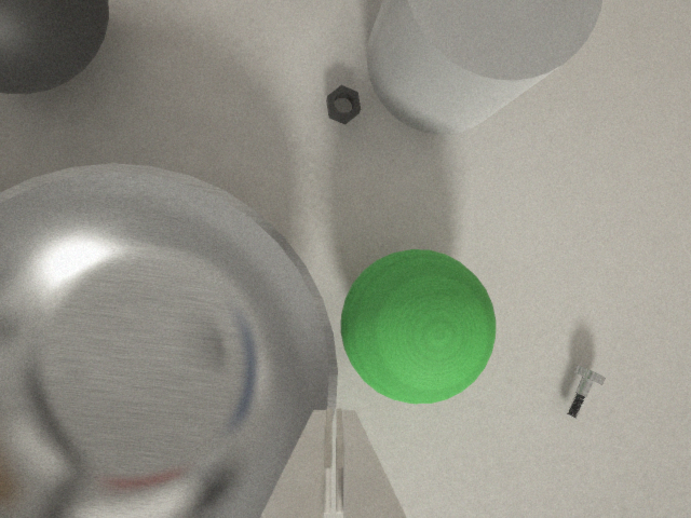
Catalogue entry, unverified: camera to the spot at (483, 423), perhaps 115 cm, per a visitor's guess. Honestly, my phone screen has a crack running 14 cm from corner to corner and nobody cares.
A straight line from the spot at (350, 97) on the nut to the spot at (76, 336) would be 14.5 cm long.
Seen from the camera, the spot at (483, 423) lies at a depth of 22.8 cm.
